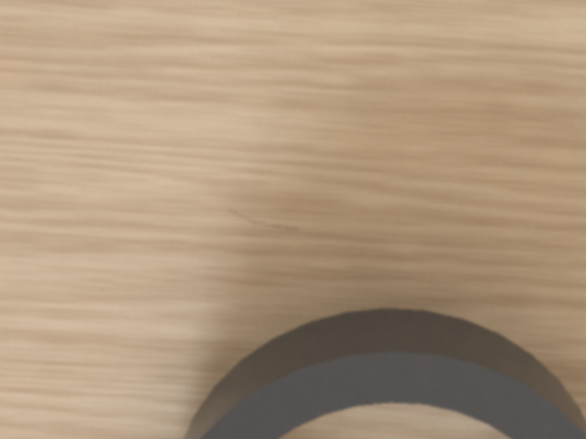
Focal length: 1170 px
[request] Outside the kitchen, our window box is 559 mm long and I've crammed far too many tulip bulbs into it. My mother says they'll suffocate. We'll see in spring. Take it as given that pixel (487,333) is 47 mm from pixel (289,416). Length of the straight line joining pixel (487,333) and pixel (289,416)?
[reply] 47 mm
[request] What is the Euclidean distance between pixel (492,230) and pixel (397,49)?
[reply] 43 mm
